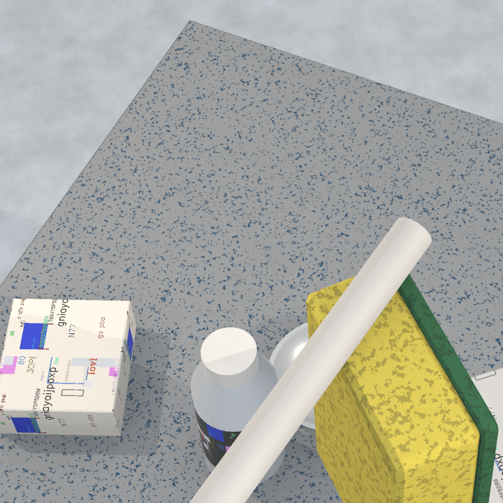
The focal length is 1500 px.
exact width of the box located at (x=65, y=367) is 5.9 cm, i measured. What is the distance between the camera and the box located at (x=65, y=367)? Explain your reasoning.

Physical size ≈ 5.9 cm (your figure)
Edges: (0, 365), (130, 368)
Size in the image = √((130 − 0)² + (368 − 365)²) = 130 px
Depth = focal length × physical size ÷ size in the image = 1500 × 5.9 ÷ 130 = 68.1 cm
